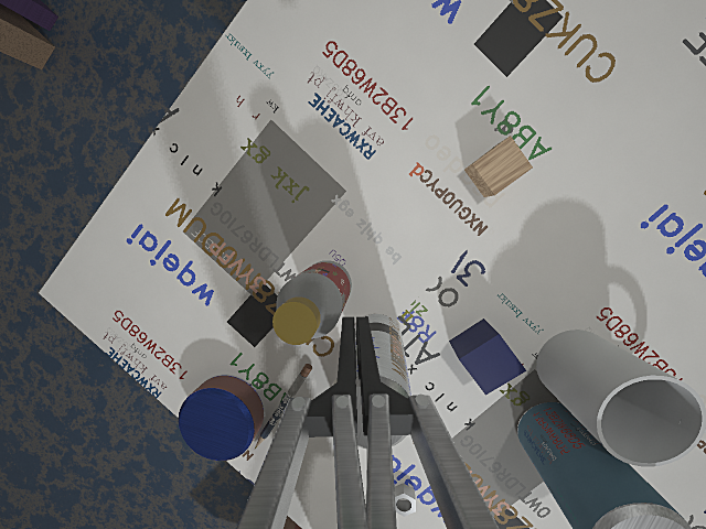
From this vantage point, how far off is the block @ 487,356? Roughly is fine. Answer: 0.27 m
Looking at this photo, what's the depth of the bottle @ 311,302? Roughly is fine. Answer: 0.21 m
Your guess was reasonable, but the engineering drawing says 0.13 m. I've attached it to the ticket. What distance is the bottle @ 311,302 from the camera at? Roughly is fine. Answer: 0.13 m
